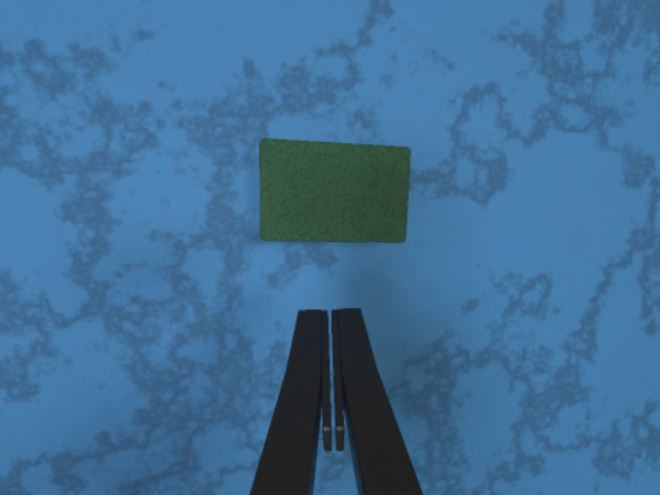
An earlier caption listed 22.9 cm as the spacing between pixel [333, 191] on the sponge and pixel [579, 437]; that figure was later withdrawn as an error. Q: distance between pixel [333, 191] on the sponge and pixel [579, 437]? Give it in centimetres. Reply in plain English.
The segment joining pixel [333, 191] on the sponge and pixel [579, 437] has a length of 29.4 cm.
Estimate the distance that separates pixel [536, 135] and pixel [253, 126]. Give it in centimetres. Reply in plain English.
In the real scene, pixel [536, 135] and pixel [253, 126] are separated by 19.5 cm, point to point.
